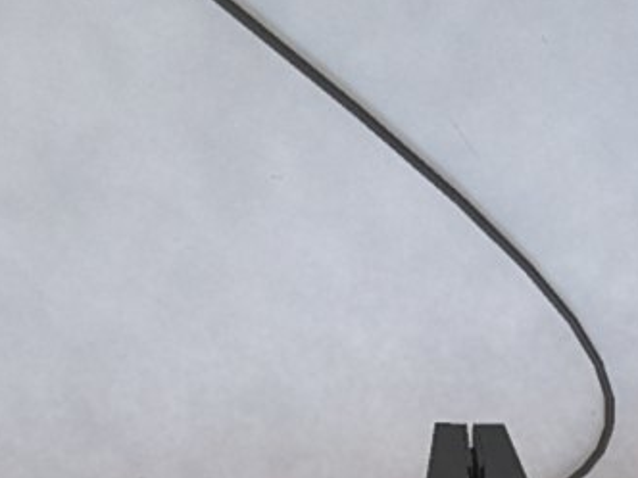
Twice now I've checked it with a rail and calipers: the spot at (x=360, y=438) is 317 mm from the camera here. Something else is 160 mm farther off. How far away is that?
477 mm
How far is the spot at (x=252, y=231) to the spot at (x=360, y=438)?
122 mm
